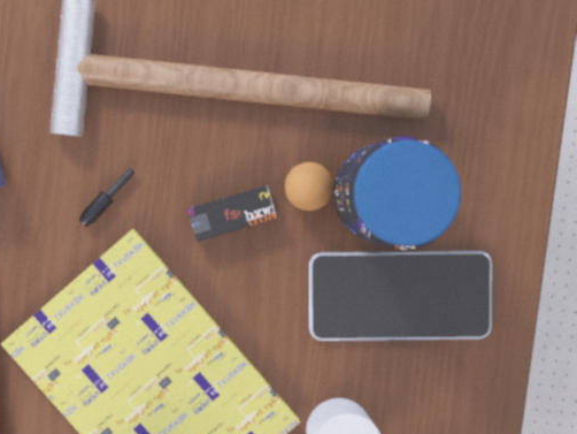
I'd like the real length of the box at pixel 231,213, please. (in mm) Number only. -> 68
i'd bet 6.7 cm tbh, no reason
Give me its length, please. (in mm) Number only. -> 68
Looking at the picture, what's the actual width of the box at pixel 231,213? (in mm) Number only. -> 27
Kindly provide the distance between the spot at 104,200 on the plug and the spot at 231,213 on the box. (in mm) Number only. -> 107
